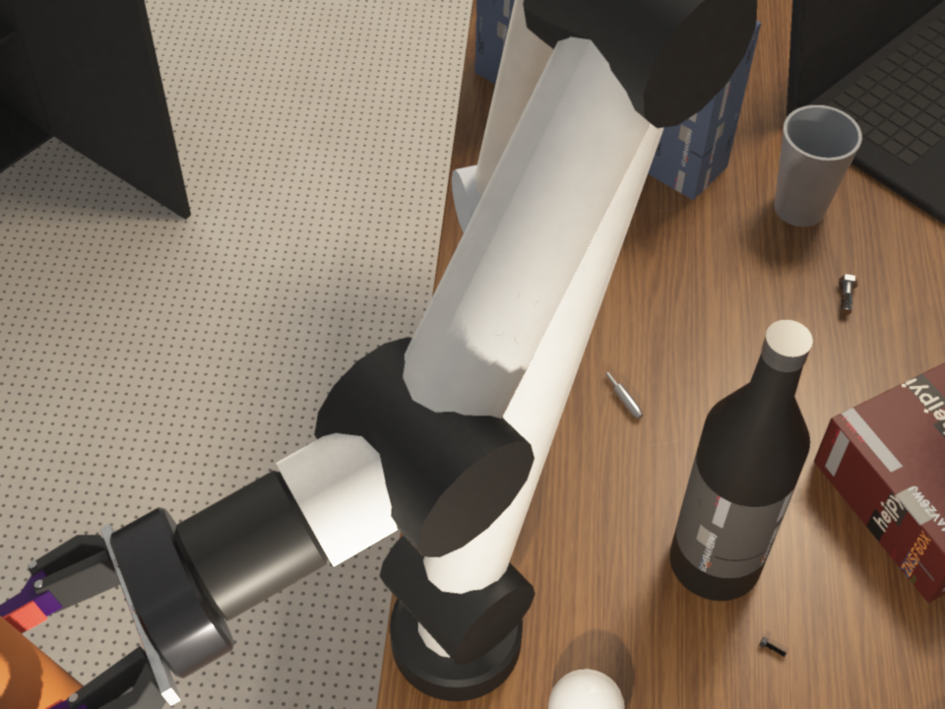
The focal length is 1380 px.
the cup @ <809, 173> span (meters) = 0.115
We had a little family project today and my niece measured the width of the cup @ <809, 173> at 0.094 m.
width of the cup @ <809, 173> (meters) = 0.094
